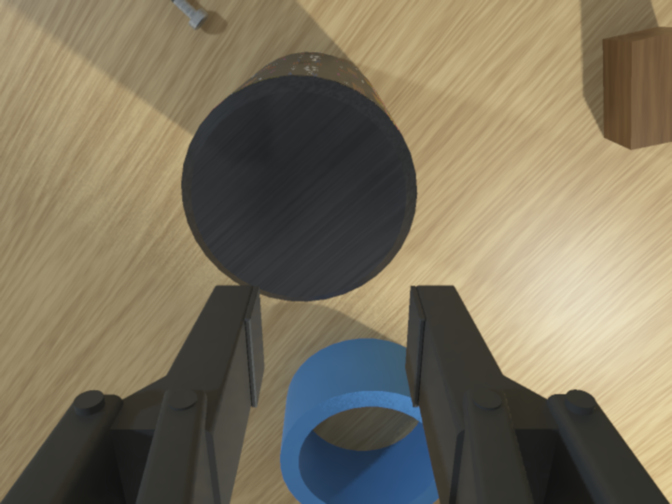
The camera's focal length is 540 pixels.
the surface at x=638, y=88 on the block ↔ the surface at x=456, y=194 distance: 92 mm
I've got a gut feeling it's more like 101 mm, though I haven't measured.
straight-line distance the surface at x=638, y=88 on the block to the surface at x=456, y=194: 92 mm
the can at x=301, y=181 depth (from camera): 164 mm
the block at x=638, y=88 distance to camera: 234 mm
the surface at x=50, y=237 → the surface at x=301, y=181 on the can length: 189 mm
